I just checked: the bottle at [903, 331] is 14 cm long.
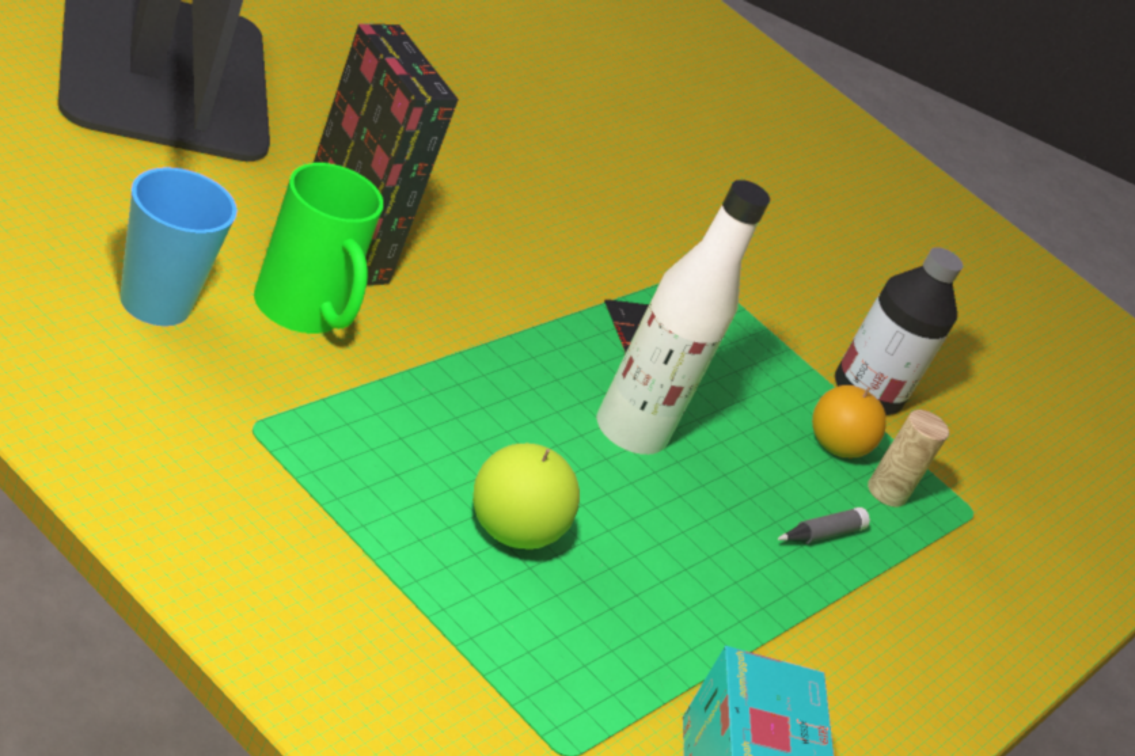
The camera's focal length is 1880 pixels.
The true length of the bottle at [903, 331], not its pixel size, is 14 cm.
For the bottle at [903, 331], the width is 7 cm.
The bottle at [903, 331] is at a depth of 165 cm.
